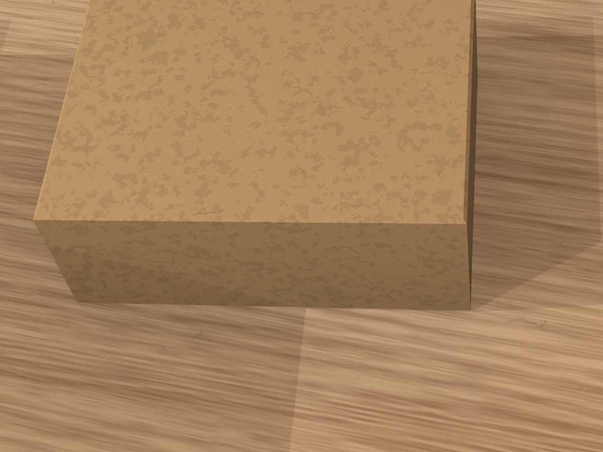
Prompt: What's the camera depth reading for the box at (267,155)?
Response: 30 centimetres

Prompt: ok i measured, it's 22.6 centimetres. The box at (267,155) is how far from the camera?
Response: 22.6 centimetres

